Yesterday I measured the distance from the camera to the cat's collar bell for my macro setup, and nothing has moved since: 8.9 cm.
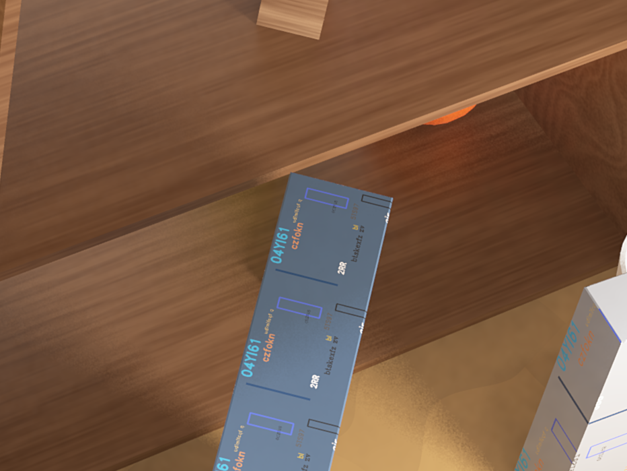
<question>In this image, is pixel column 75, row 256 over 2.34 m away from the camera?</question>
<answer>No</answer>
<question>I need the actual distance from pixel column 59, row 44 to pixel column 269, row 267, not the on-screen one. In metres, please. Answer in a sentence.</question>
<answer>The Euclidean distance from pixel column 59, row 44 to pixel column 269, row 267 measures 0.2 m.</answer>
